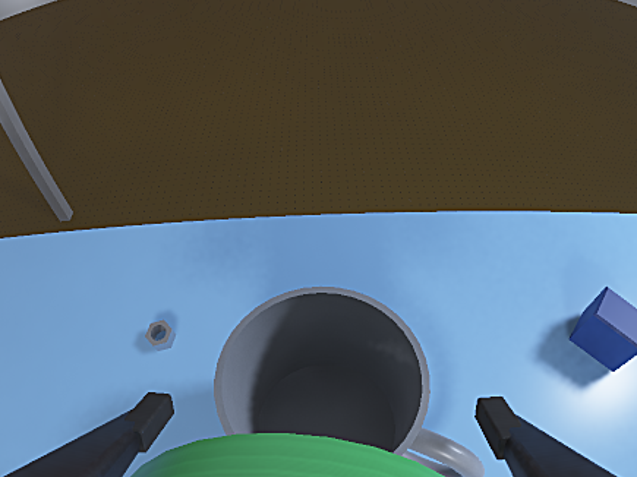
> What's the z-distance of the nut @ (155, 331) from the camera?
Close to 25.1 cm.
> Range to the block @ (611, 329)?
Close to 20.5 cm.
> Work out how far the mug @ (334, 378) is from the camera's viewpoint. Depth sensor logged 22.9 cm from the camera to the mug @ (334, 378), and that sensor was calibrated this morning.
Based on your figure, 22.9 cm.
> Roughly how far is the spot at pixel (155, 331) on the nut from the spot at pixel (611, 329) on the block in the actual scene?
It comes to 27.9 cm.
